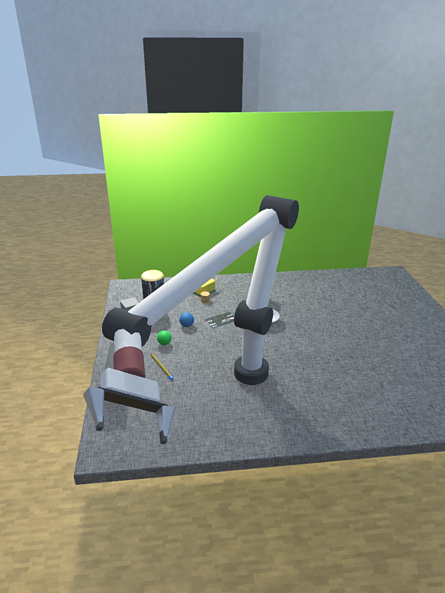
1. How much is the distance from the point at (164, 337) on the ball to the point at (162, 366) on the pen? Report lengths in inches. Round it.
4
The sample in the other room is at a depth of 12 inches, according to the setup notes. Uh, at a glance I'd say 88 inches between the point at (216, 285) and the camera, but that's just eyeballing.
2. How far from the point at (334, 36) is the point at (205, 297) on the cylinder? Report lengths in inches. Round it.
129
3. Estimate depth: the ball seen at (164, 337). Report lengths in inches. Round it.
50
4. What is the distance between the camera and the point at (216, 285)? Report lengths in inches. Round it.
63
